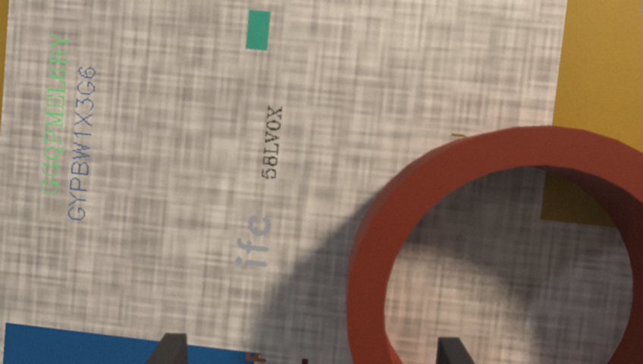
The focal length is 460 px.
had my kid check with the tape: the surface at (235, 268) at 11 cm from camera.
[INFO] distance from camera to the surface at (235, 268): 11 cm
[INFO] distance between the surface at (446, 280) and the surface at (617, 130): 5.2 cm
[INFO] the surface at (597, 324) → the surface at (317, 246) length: 6.8 cm
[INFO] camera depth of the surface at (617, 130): 10.4 cm
